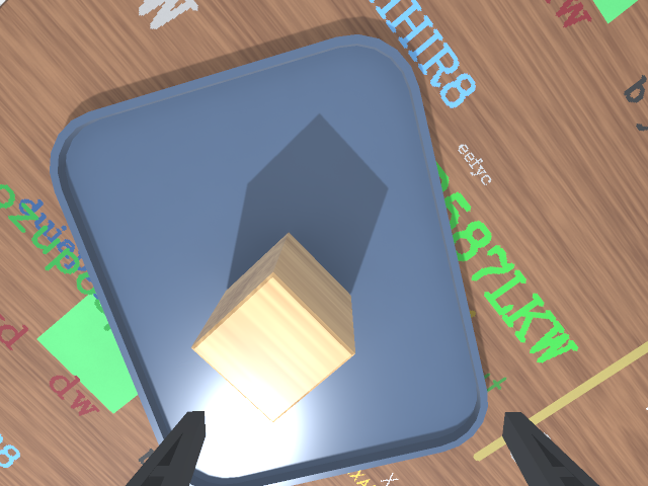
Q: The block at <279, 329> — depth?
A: about 21.7 centimeters
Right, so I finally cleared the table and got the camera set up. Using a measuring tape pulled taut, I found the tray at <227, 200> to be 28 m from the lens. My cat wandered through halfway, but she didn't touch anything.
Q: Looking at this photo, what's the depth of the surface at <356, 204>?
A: about 27.8 centimeters
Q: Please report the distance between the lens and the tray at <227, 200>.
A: About 28 centimeters, going by the photo. Is 28 m a typo?
